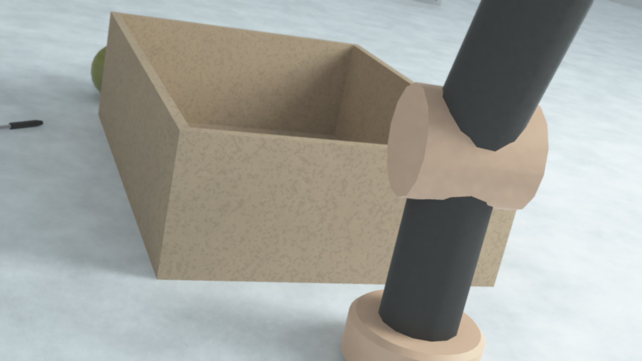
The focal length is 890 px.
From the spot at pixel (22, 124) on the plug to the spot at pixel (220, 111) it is 23.5cm.
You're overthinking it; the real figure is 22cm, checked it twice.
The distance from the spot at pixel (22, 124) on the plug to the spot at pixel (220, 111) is 22cm.
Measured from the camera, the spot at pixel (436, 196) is 52.1cm away.
